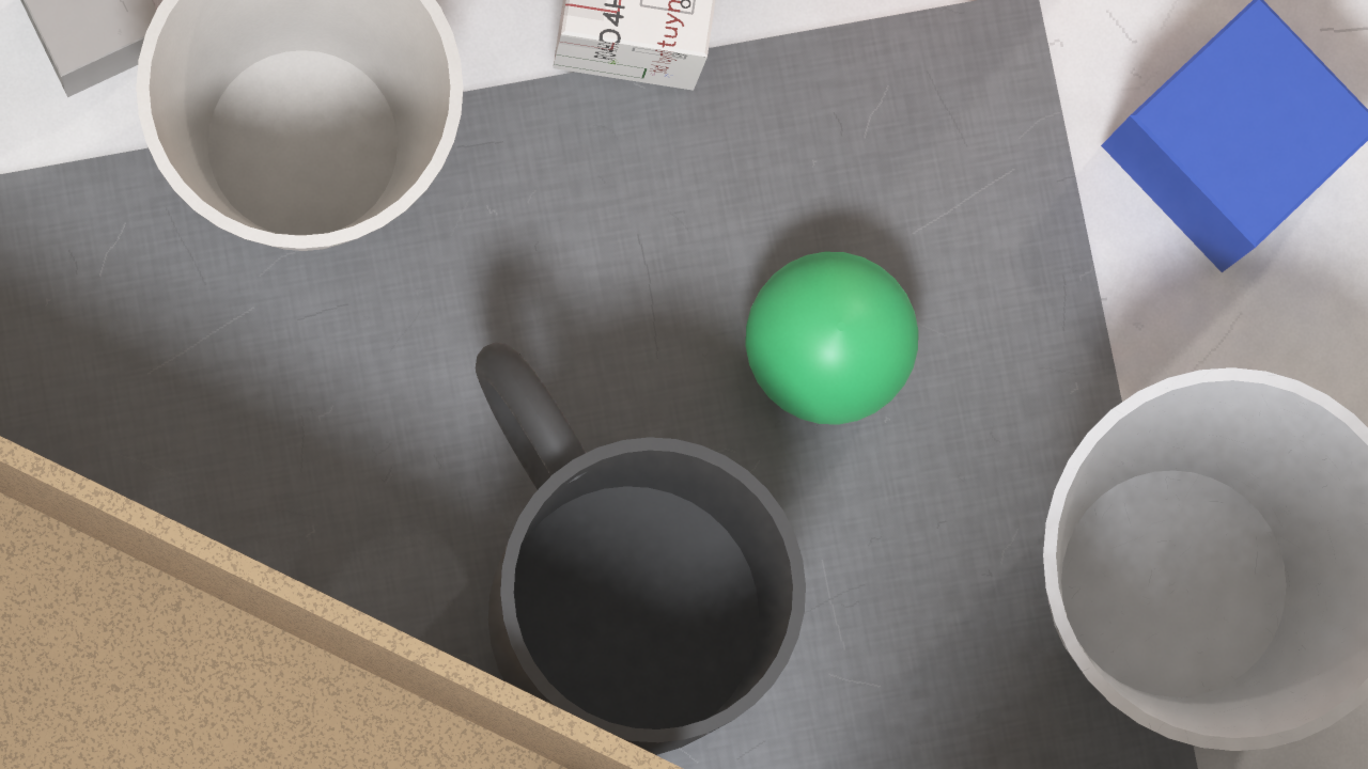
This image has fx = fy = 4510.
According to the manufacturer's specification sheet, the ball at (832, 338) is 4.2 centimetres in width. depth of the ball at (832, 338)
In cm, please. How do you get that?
Actual size: about 4.2 cm (from the question)
Endpoints: (746, 338), (917, 338)
Apparent size = 917 - 746 = 171 px
Distance = focal length * actual size / apparent size = 4510 * 4.2 / 171 = 110.8 cm
